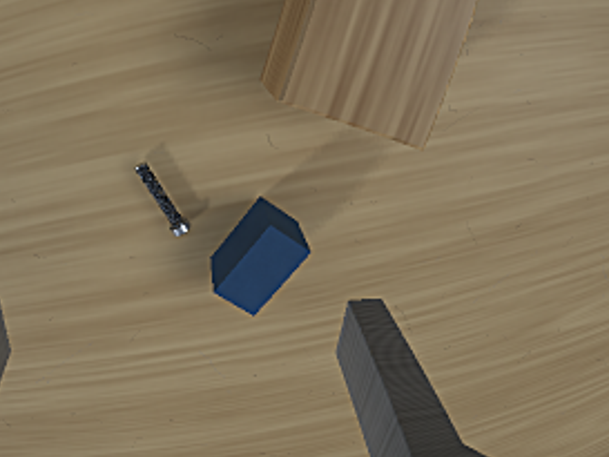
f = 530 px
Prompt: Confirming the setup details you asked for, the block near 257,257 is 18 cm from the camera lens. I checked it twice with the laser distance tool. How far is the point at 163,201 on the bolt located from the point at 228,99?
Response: ~4.4 cm

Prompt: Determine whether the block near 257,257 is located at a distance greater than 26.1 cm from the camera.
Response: nope

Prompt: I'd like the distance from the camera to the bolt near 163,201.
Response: ~18.4 cm

